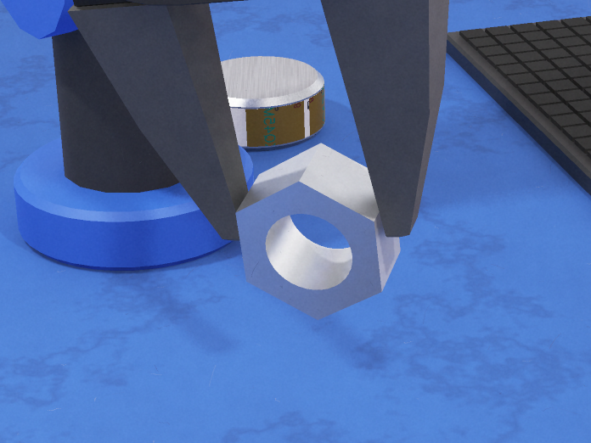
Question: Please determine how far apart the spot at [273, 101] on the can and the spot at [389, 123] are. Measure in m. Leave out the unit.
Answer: 0.631

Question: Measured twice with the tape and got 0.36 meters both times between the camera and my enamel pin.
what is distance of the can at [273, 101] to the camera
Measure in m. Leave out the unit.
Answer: 1.067

